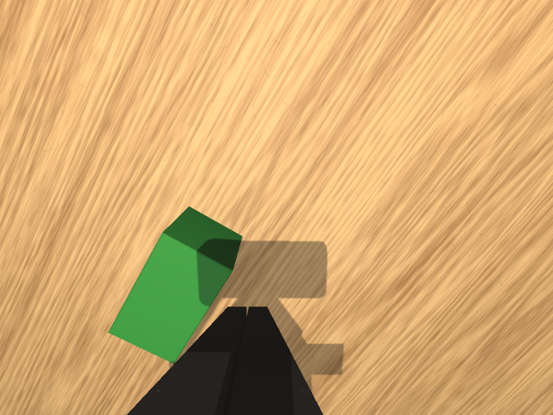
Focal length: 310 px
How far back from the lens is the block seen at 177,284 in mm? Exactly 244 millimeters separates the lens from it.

244

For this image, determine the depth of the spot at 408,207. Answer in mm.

309

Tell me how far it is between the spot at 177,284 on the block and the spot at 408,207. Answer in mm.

229

